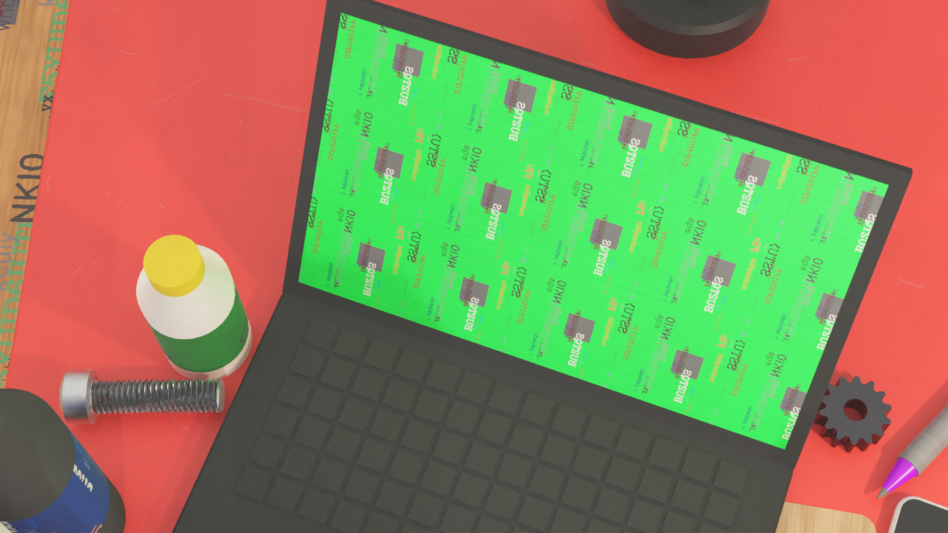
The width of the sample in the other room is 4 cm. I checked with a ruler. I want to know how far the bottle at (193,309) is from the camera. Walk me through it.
True span ~ 5.0 cm
Endpoints: (150, 325), (236, 288)
Span in the image = sqrt((236 - 150)**2 + (325 - 288)**2) = 94 px
Focal length ~ 1540 px
Distance from the camera = focal length * true span / span in the image = 1540 * 5.0 / 94 = 81.9 cm
